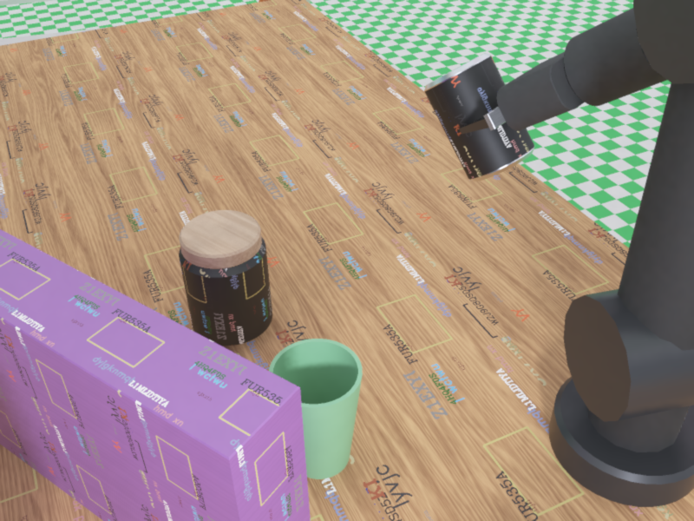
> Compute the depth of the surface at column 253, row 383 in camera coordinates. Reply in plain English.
The depth at the surface at column 253, row 383 is 39 centimeters.
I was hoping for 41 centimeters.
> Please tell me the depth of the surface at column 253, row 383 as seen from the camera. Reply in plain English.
The depth of the surface at column 253, row 383 is 39 centimeters.
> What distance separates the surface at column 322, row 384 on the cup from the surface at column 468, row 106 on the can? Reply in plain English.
The Euclidean distance from the surface at column 322, row 384 on the cup to the surface at column 468, row 106 on the can measures 31.9 centimeters.
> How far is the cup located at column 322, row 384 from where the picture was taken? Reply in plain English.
Along the camera's viewing axis, the cup located at column 322, row 384 is 56.1 centimeters out.
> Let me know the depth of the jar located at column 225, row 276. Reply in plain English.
The jar located at column 225, row 276 is at a depth of 61.2 centimeters.
